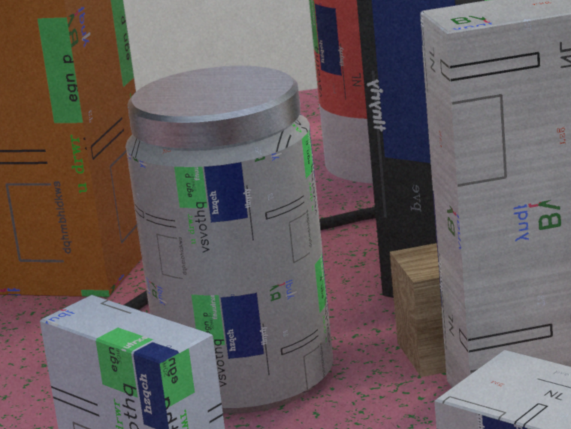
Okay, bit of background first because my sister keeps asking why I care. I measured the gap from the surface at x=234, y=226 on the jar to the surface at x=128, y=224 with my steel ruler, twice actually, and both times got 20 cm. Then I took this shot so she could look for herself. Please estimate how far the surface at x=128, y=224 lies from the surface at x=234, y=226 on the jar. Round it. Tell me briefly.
Straight line: 20 cm.

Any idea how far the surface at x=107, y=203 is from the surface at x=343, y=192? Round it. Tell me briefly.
It comes to 17 cm.

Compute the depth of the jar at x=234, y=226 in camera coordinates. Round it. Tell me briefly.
67 cm from the camera.

